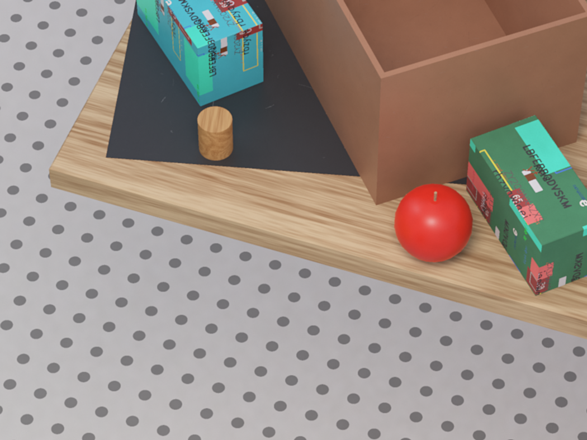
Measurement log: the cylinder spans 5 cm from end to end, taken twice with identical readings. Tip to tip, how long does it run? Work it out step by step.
Real span: about 5.0 cm (from the question)
There's nothing to calculate: the length is 5.0 cm.
